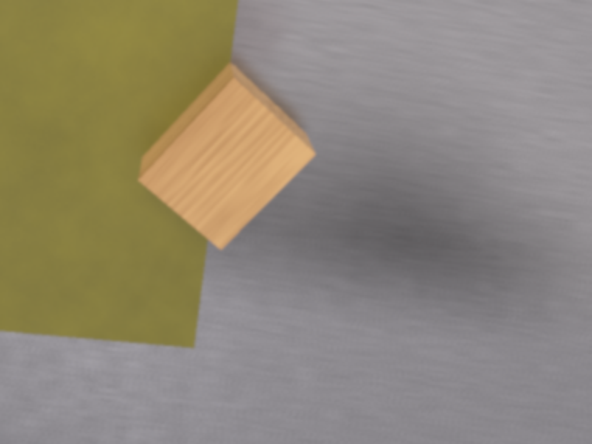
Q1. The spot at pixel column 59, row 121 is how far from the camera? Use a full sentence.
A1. The camera sees the spot at pixel column 59, row 121 at a depth of 36.2 cm.

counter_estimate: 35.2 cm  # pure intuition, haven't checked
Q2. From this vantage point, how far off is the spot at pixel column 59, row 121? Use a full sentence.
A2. The spot at pixel column 59, row 121 is at a depth of 36.2 cm.

